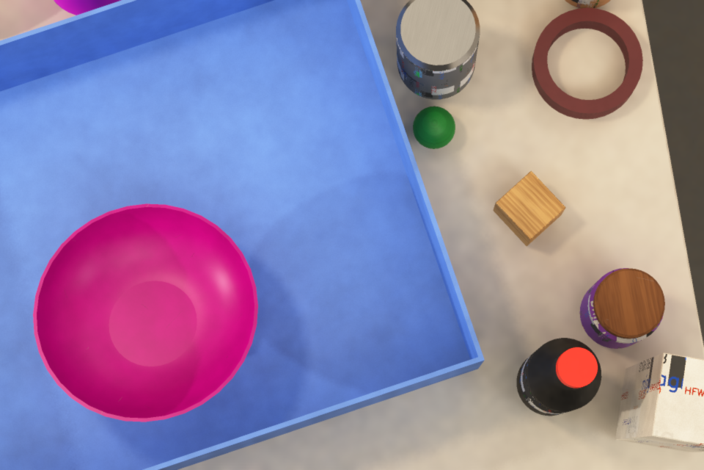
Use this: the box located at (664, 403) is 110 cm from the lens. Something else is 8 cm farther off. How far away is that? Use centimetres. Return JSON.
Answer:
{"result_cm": 118}
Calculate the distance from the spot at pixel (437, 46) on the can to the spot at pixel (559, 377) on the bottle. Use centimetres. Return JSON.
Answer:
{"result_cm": 32.4}
